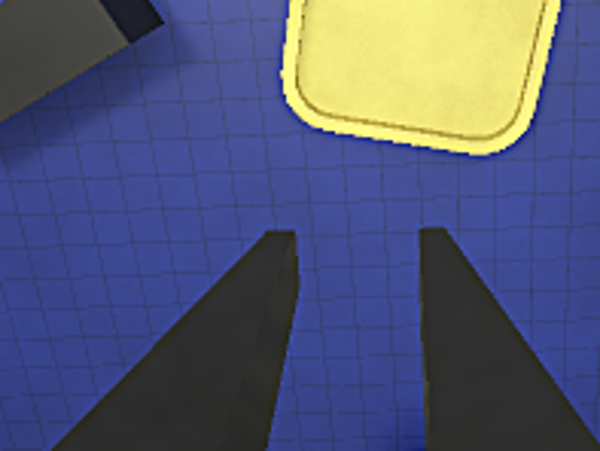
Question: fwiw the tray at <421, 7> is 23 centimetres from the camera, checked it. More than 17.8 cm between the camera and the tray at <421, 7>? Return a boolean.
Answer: True

